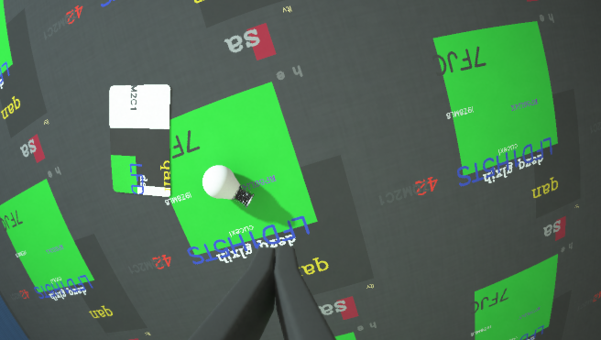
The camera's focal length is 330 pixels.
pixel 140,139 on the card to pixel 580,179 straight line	39.5 cm
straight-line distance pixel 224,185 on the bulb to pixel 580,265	37.7 cm
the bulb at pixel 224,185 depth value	21.6 cm
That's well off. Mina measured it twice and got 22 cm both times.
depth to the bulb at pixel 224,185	22 cm
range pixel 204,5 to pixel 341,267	23.1 cm
